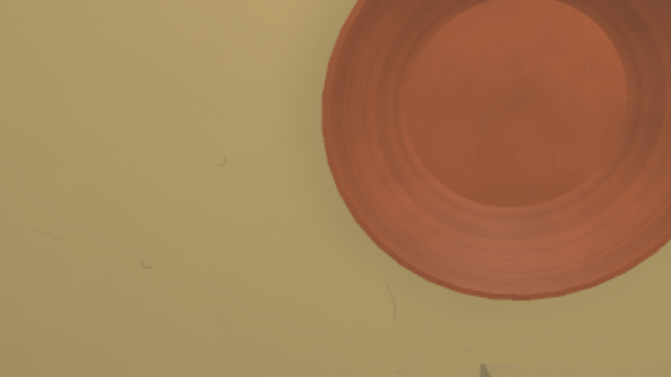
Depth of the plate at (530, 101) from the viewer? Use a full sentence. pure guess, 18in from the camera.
The range from the camera to the plate at (530, 101) is 13.8in.
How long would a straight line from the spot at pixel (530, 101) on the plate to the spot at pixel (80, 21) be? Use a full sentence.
As the crow flies, the spot at pixel (530, 101) on the plate to the spot at pixel (80, 21) is 8.2in.
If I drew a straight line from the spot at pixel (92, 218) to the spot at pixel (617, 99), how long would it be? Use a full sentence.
The distance from the spot at pixel (92, 218) to the spot at pixel (617, 99) is 10in.
